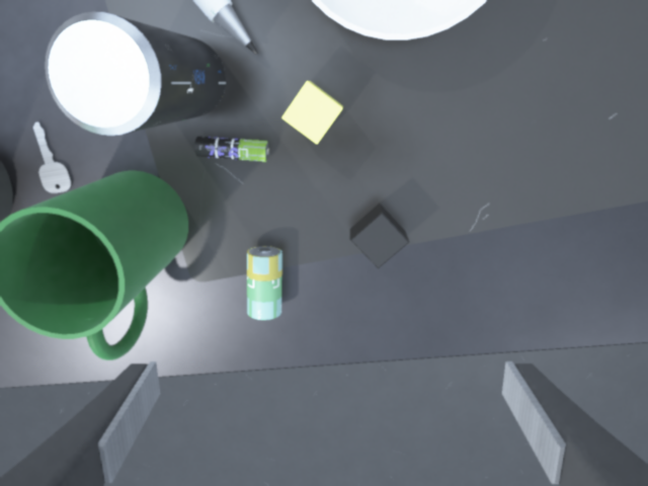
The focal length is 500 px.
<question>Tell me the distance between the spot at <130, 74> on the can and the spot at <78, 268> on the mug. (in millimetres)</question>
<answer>180 mm</answer>
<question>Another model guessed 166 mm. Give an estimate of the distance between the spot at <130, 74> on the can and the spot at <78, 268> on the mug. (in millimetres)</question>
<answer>180 mm</answer>
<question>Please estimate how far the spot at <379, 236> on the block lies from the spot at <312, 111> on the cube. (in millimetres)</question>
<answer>95 mm</answer>
